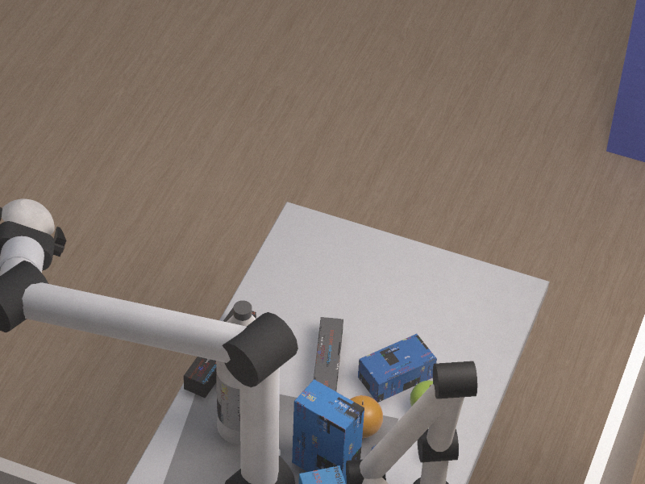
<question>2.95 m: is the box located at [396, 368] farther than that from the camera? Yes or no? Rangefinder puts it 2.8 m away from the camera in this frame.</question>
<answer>No.</answer>
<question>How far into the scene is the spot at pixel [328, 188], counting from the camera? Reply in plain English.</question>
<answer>The distance from the camera to the spot at pixel [328, 188] is 3.88 m.</answer>
